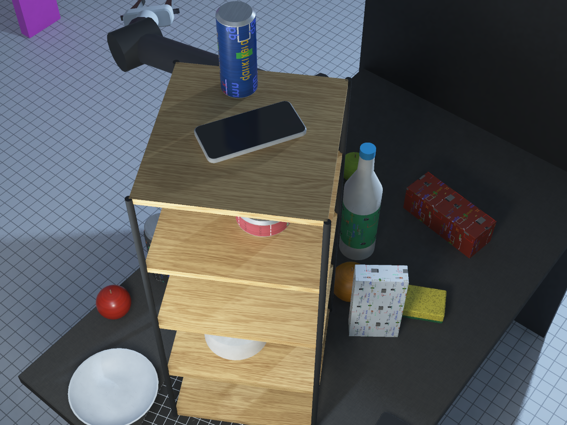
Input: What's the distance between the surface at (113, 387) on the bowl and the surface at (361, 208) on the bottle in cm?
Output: 58.4
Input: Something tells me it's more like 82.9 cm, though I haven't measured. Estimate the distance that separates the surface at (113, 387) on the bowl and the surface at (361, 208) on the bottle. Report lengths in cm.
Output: 58.4
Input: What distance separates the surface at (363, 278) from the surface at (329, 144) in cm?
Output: 44
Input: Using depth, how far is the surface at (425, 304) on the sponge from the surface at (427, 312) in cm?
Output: 1.9
